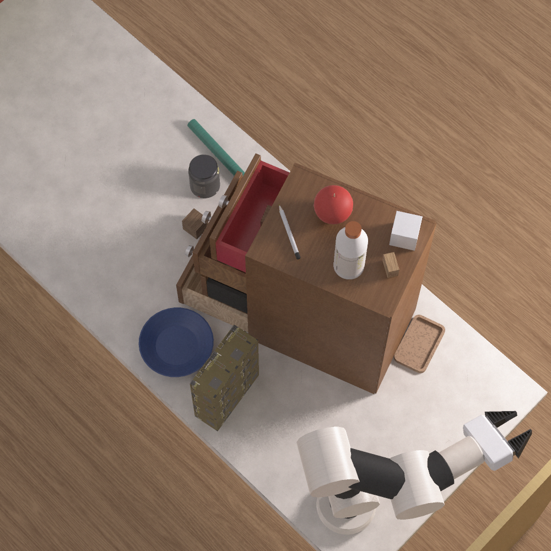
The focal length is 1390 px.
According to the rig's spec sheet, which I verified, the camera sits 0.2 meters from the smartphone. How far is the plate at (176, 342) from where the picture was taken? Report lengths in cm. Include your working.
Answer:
Actual size ≈ 16.4 cm
Edges: (139, 342), (213, 342)
Apparent size = 213 − 139 = 74 px
Depth = focal length × actual size ÷ apparent size = 1390 × 16.4 ÷ 74 = 308.1 cm
